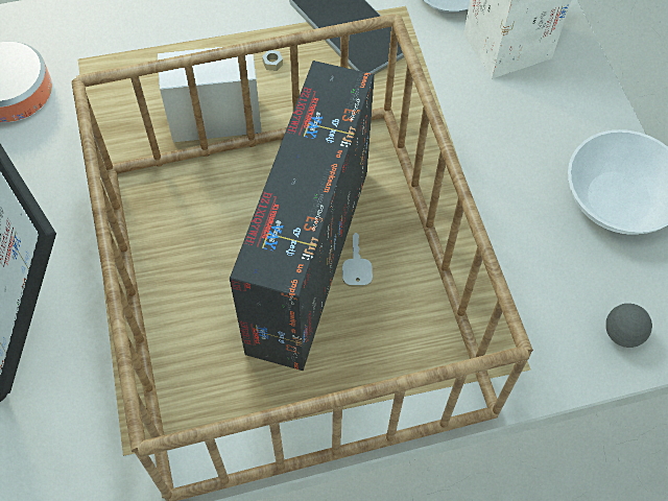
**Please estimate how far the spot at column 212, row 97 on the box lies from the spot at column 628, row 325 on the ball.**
My estimate is 439 mm.

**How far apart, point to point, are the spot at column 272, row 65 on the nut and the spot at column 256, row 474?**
About 437 mm.

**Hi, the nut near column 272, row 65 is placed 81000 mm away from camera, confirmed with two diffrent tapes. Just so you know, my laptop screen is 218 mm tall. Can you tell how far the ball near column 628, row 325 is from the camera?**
Looks like 801 mm.

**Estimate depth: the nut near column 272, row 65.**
About 971 mm, going by the photo. Is 81000 mm a typo?

